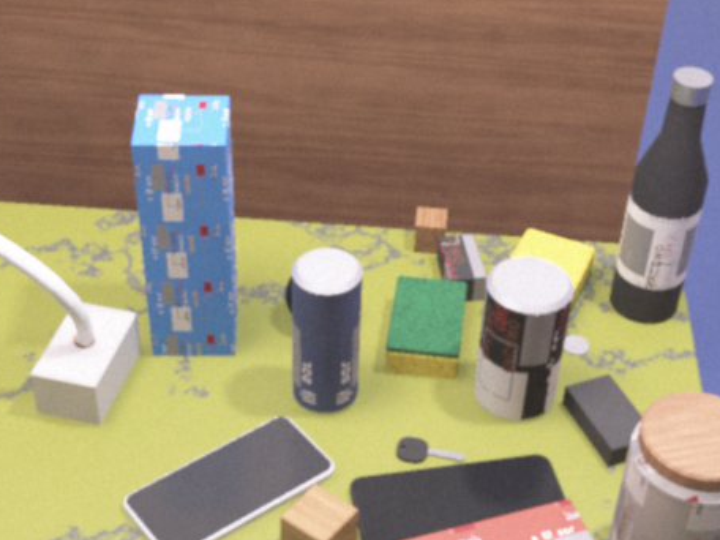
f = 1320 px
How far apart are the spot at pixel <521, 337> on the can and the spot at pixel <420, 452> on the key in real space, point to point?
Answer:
4.8 inches or so.
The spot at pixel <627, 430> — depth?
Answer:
The camera is 40.1 inches from the spot at pixel <627, 430>.
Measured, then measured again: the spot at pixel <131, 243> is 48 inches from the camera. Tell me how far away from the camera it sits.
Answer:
That's 48 inches.
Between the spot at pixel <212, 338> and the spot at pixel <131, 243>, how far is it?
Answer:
It comes to 6.9 inches.
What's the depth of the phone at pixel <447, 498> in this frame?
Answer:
38.7 inches from the camera.
